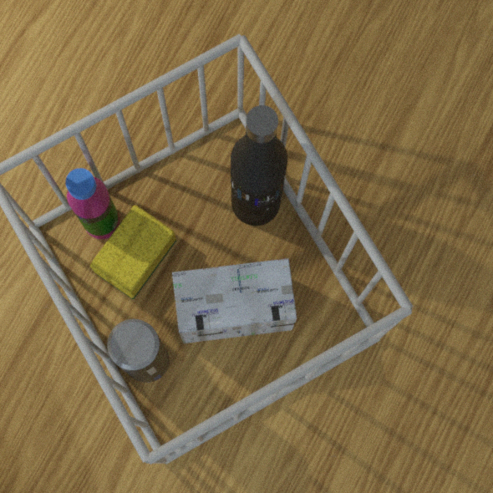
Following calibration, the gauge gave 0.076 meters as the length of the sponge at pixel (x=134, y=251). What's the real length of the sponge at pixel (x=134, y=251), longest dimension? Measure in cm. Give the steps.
True size ~ 7.6 cm (your figure)
No estimate is needed, so the answer is 7.6 cm.
